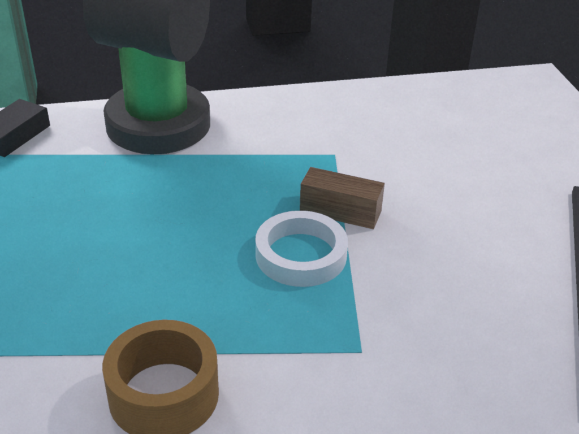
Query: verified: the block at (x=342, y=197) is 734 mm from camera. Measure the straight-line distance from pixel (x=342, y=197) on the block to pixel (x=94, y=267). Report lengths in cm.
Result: Measured in 3D, the distance from pixel (x=342, y=197) on the block to pixel (x=94, y=267) is 22.7 centimetres.
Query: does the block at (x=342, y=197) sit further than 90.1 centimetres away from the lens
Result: nope
